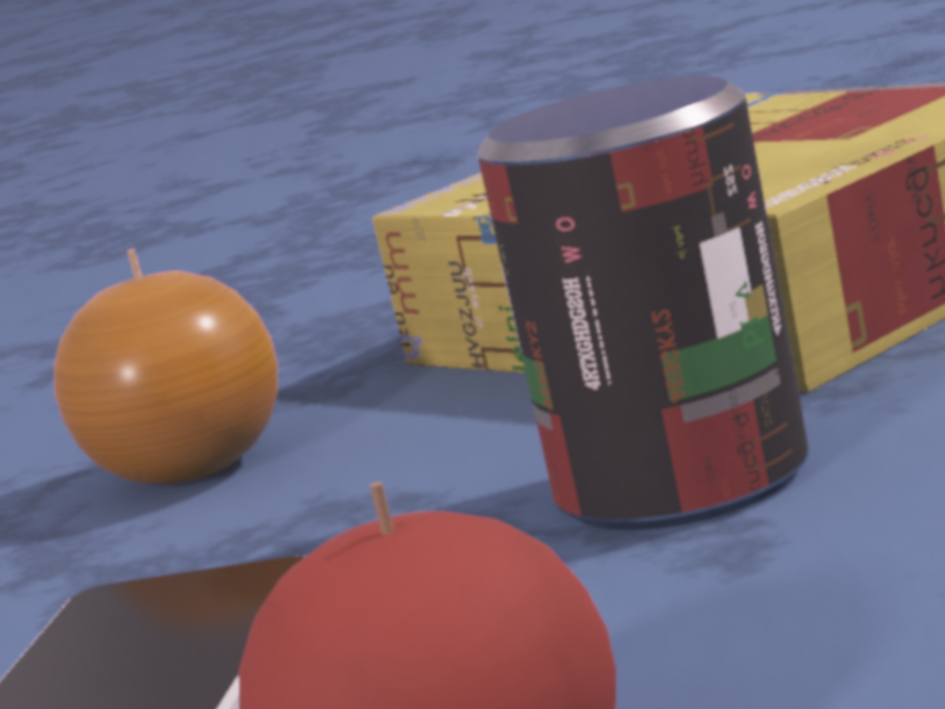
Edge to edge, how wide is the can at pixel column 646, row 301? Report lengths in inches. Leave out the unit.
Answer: 2.8
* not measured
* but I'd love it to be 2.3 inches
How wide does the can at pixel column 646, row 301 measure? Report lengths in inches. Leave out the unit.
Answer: 2.8
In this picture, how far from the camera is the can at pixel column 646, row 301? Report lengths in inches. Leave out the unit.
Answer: 23.6
